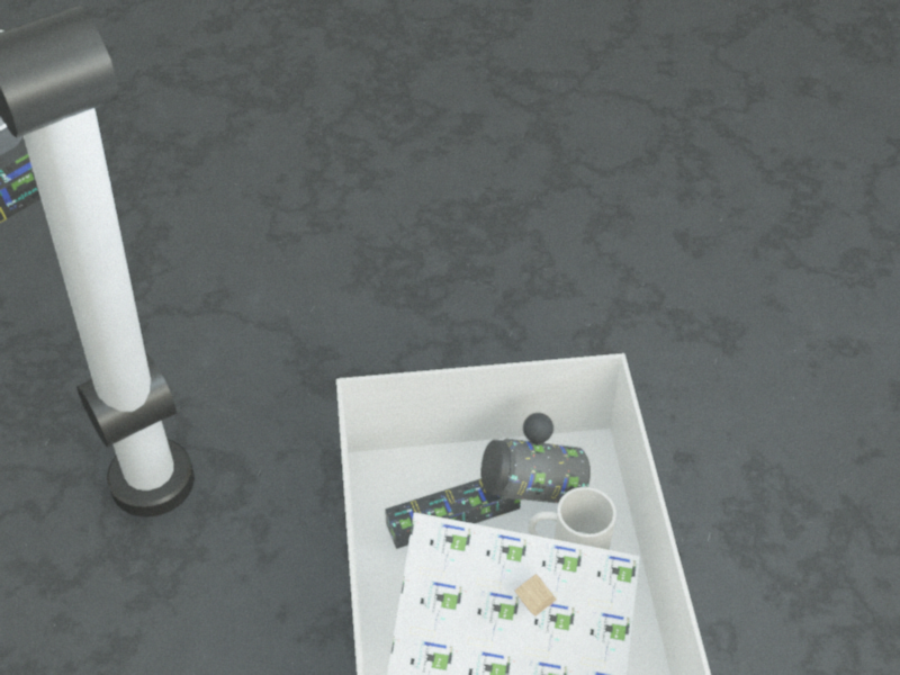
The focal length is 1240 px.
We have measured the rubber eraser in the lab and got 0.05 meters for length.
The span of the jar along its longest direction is 0.15 meters.
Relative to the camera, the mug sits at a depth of 1.71 meters.
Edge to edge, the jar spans 0.08 meters.
